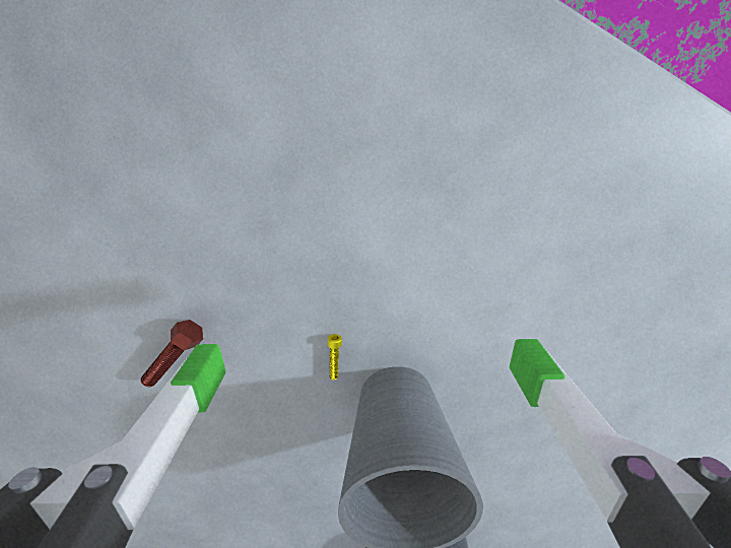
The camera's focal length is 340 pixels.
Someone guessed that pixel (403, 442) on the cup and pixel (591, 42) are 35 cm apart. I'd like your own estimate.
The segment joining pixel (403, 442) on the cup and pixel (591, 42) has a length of 20.1 cm.
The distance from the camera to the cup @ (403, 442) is 16.2 cm.
